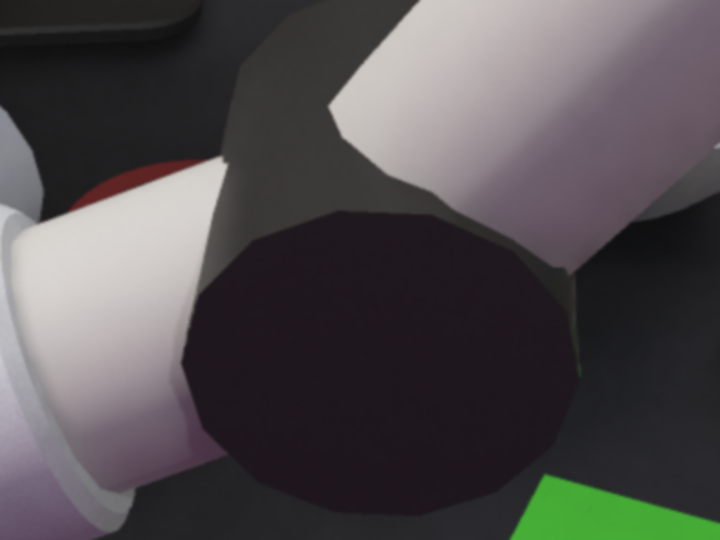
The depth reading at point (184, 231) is 41.1 centimetres.
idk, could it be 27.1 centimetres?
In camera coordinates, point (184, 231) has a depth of 41.1 centimetres.
